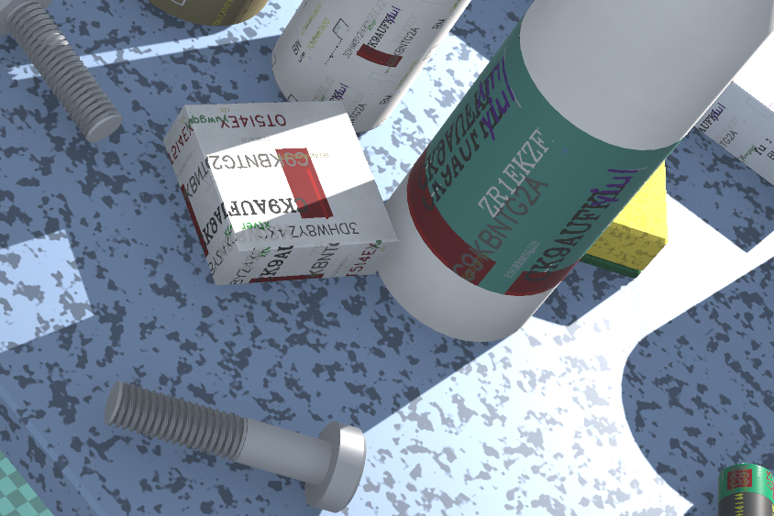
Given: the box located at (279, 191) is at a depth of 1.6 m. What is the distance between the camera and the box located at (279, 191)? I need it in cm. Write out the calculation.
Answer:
Distance from the camera ≈ 160.0 cm (your figure)
Answer: 160.0 cm
